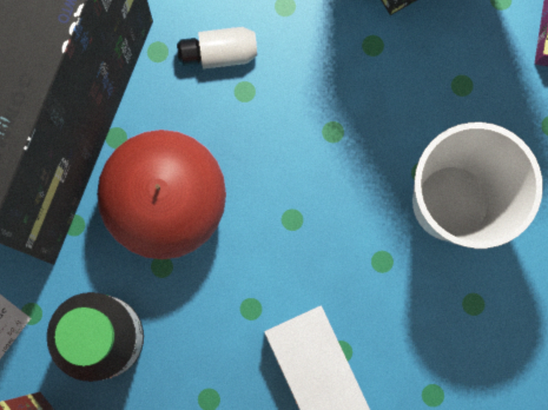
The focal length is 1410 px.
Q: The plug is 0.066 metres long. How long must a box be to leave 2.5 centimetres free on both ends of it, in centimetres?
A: It works out to 11.6 centimetres.
